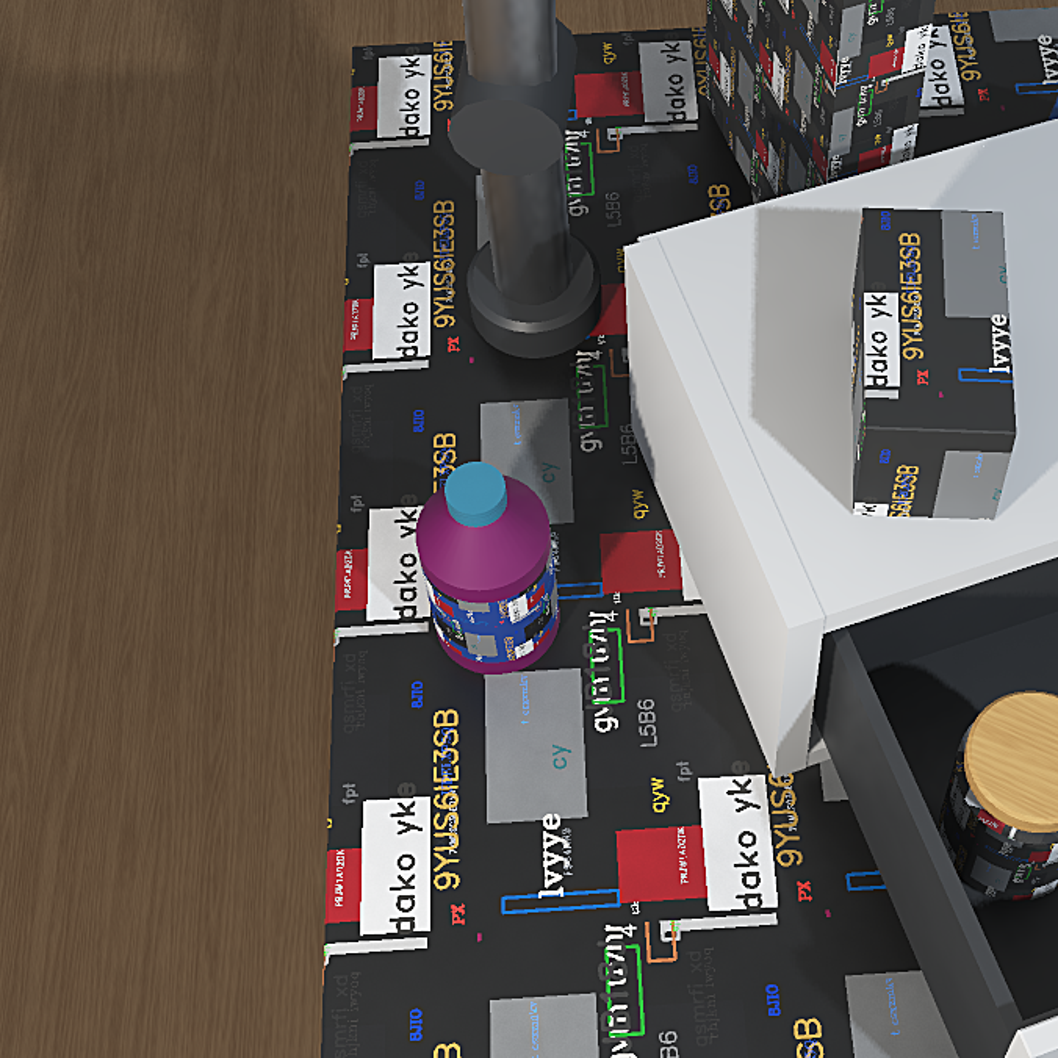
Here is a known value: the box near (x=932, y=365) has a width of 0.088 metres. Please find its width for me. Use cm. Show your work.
Real span = 8.8 cm (as stated)
There's nothing to calculate: the width is 8.8 cm.
